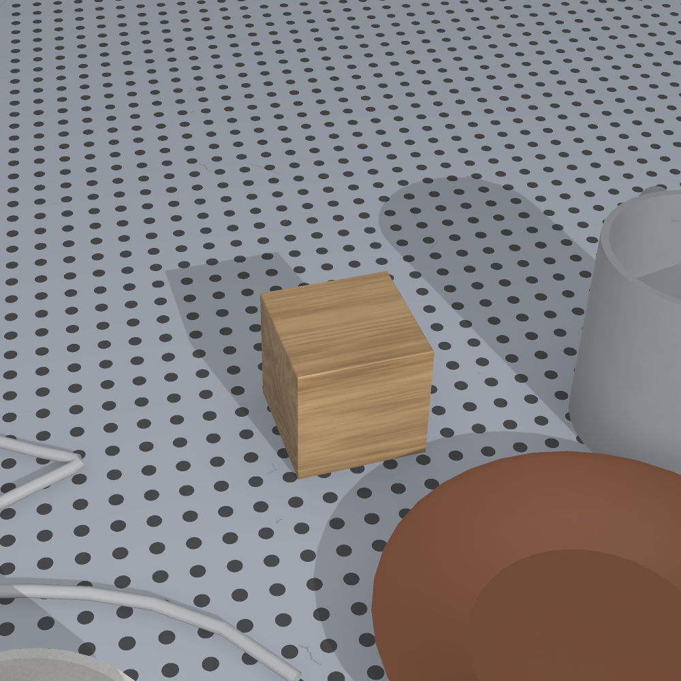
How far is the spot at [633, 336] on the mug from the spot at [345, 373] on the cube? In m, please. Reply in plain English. Just about 0.105 m.
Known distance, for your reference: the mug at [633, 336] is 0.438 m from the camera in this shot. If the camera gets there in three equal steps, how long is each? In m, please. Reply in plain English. That comes to 0.146 m.
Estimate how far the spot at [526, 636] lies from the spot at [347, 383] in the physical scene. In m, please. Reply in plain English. Straight line: 0.109 m.
